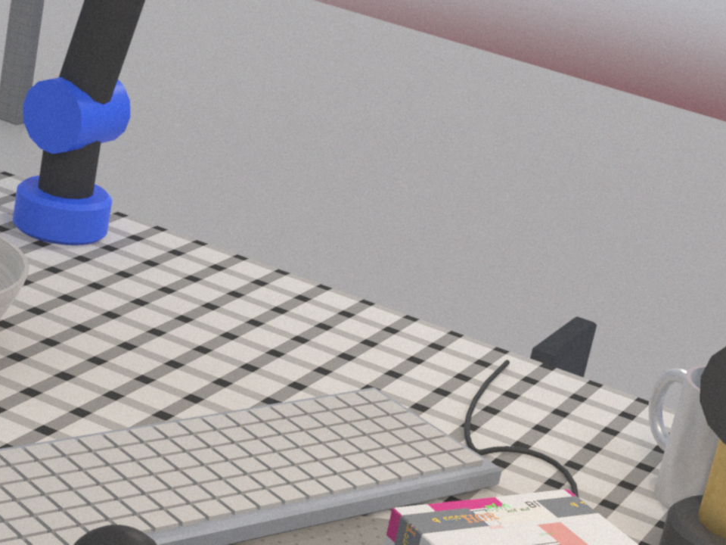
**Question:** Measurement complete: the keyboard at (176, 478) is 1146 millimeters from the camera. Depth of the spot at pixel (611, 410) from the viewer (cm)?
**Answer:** Roughly 143.2 centimetres.

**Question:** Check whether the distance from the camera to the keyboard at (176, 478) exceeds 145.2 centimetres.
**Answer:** No.

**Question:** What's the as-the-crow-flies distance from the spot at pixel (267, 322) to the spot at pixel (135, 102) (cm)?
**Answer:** Roughly 319.4 centimetres.

